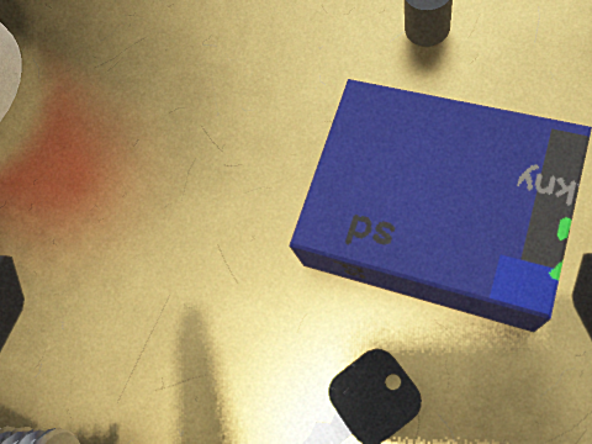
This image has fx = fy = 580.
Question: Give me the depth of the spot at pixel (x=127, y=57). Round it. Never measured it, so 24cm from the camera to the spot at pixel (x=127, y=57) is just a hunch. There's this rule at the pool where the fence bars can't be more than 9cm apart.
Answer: The spot at pixel (x=127, y=57) has a depth from the camera of 20cm.

